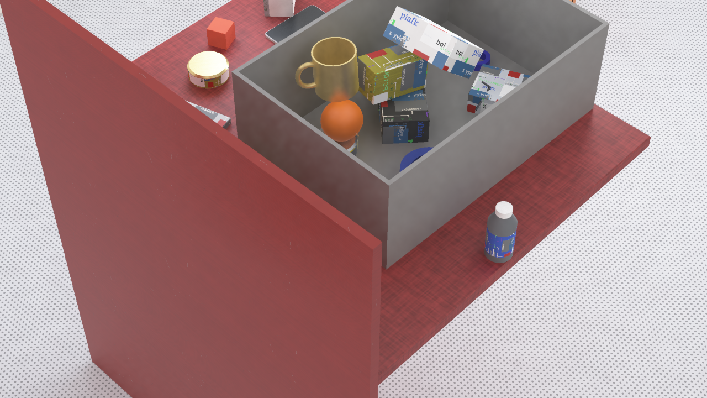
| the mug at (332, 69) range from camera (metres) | 2.3 |
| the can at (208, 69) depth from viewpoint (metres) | 2.6 |
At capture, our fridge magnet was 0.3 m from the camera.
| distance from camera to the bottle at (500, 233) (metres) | 2.2 |
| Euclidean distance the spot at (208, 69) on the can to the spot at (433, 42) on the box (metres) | 0.5 |
